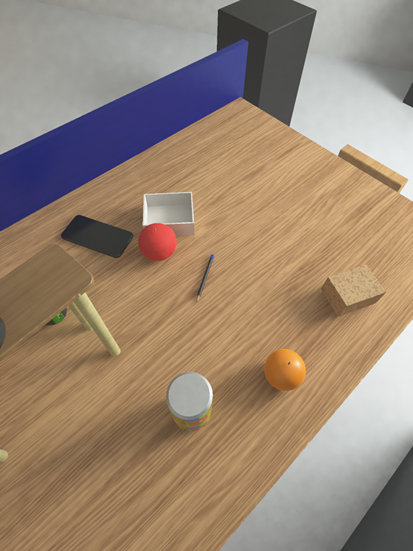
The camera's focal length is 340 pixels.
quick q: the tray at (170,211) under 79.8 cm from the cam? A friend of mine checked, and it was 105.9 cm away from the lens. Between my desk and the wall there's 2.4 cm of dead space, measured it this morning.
No
